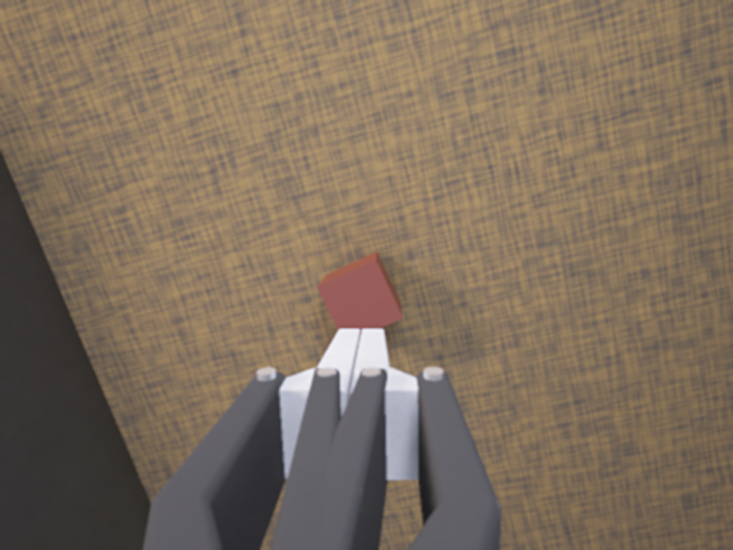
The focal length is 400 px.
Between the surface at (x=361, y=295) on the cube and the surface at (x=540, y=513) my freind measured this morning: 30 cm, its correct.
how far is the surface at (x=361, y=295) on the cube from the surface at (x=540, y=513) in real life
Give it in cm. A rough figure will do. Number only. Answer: 30
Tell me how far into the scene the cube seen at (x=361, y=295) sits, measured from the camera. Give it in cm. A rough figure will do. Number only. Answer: 32
